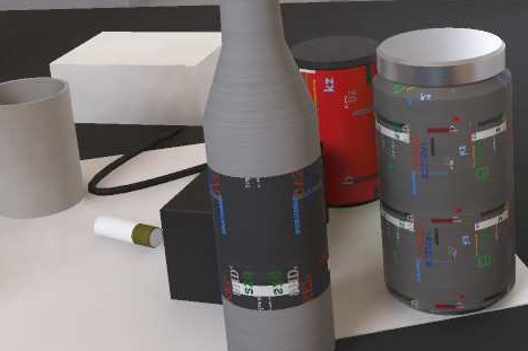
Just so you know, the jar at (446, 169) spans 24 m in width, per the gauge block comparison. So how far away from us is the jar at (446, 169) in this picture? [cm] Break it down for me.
24 m can't be right, so I'll go by the picture.
Real size: about 7.6 cm
Endpoints: (377, 173), (512, 170)
Apparent size = sqrt((512 - 377)^2 + (173 - 170)^2) = 135 px
Focal length: about 1090 px
Depth = focal length * real size / apparent size = 1090 * 7.6 / 135 = 61.4 cm
